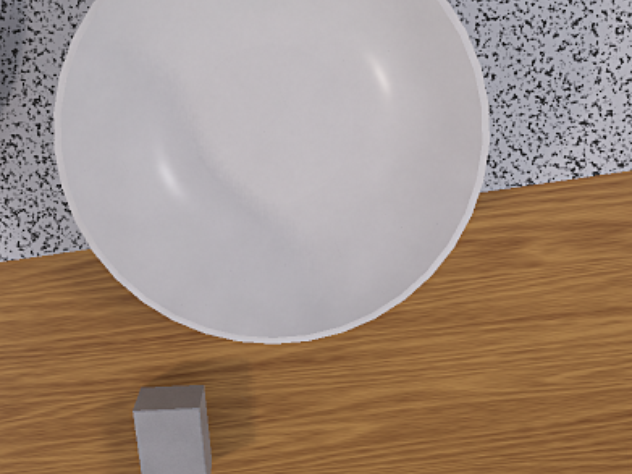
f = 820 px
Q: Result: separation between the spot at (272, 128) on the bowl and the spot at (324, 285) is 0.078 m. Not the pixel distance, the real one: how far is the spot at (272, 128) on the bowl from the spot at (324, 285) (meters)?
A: 0.078
